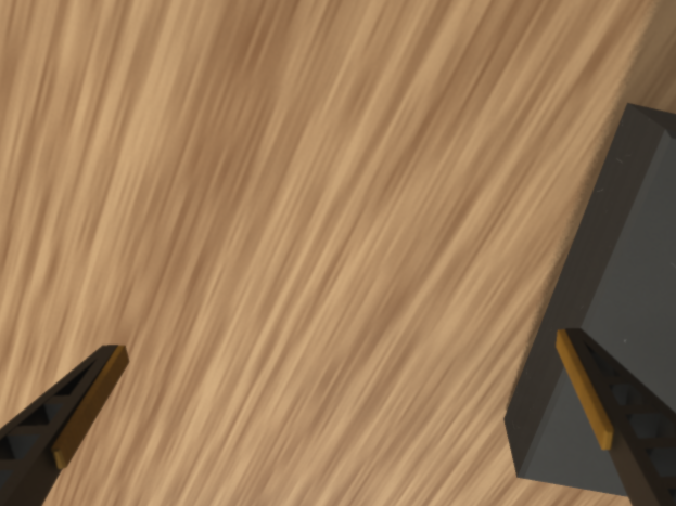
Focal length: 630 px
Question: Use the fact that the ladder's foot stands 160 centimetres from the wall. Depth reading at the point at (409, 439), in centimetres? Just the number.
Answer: 19.1

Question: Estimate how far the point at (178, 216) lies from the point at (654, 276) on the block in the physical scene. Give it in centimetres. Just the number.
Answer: 11.5

